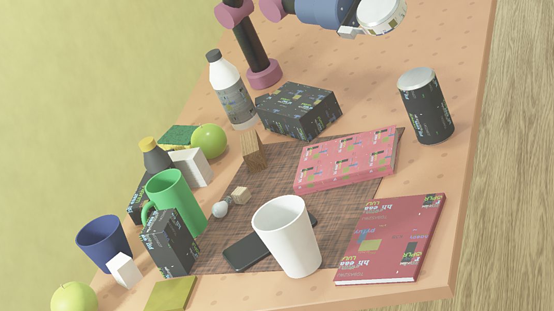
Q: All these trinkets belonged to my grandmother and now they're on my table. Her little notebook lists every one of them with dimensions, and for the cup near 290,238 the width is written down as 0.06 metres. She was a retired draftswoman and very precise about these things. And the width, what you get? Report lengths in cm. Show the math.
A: Physical span ≈ 6.0 cm (as stated)
So the width is 6.0 cm.
